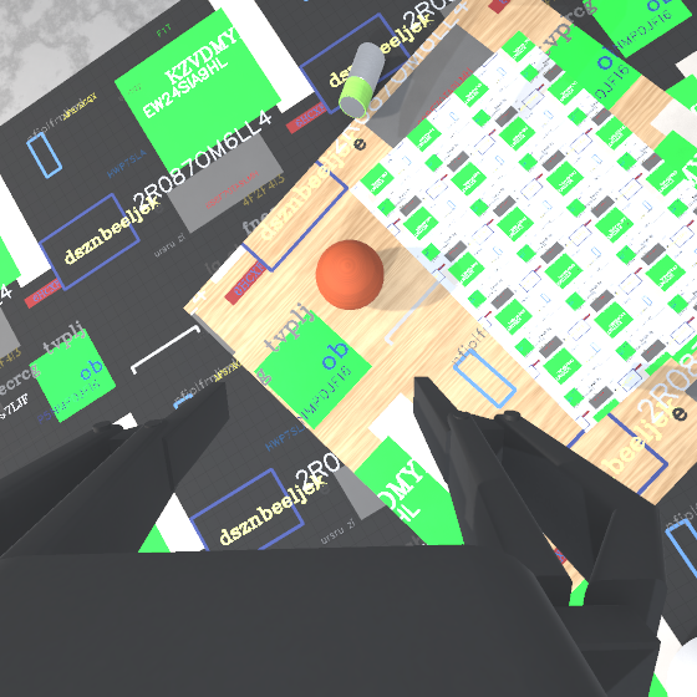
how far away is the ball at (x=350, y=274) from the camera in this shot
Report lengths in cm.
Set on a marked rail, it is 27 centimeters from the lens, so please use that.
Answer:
You said it's 27 cm.
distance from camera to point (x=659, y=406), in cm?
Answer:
The camera is 30.2 cm from point (x=659, y=406).
